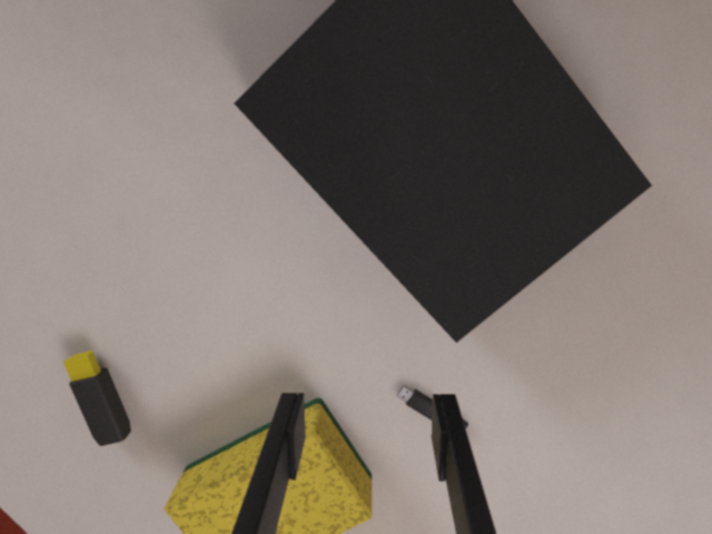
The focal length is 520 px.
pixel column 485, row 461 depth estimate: 31 centimeters
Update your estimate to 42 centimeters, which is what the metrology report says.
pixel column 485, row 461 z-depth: 42 centimeters
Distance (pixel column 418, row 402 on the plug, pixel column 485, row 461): 8 centimeters
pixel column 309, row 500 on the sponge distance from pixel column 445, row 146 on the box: 26 centimeters
